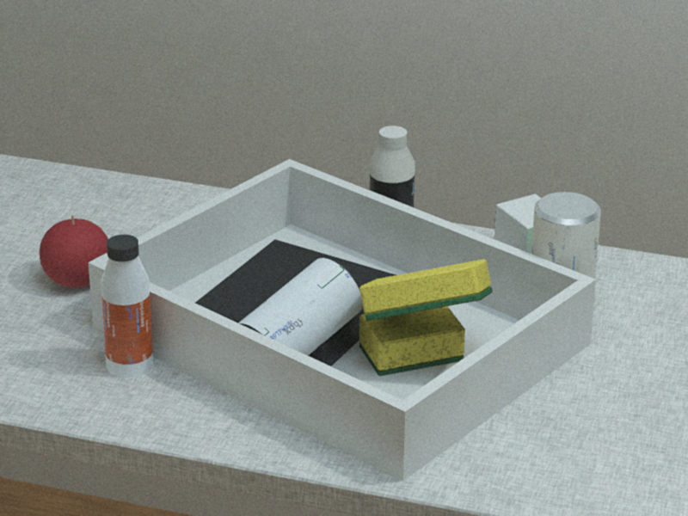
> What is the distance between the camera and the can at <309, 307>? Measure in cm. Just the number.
178
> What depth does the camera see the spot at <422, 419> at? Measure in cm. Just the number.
166
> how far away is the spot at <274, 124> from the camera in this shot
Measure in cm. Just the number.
248
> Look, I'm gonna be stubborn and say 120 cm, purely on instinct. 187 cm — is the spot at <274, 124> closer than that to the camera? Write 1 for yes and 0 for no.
0
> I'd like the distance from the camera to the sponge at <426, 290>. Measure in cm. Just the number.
176
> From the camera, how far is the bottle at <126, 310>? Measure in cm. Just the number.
178
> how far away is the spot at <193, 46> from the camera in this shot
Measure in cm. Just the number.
246
